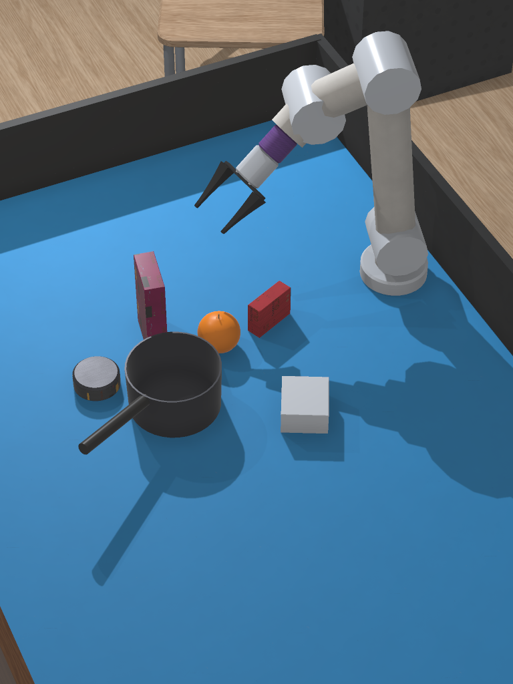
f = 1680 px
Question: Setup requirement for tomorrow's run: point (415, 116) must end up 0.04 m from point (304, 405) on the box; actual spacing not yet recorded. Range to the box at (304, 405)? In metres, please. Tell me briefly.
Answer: About 2.94 m from the camera.

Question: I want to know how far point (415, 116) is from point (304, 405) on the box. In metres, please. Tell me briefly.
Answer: Around 2.16 m.

